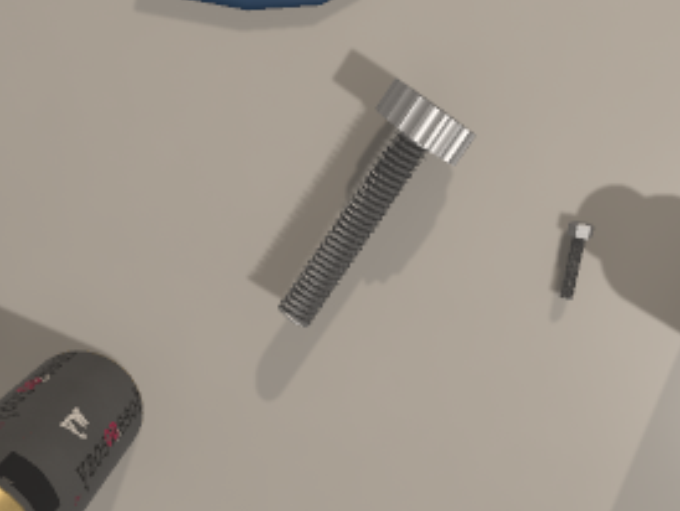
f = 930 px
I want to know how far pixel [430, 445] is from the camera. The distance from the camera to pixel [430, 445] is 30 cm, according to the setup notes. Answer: 30 cm
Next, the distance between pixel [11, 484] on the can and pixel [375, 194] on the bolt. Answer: 12.4 cm
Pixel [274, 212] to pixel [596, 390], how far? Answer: 11.7 cm
